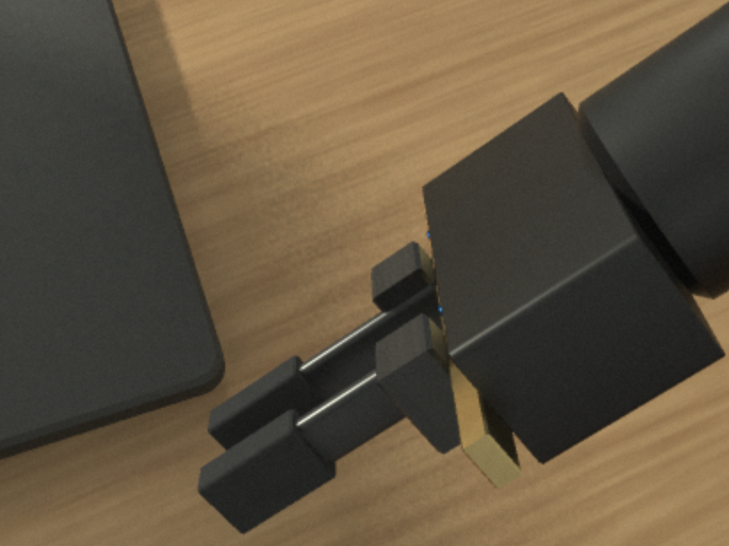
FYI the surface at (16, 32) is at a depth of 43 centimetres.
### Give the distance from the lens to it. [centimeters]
43 cm

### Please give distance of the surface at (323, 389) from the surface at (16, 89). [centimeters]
approximately 20.8 cm

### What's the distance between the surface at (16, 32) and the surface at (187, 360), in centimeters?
approximately 15.4 cm

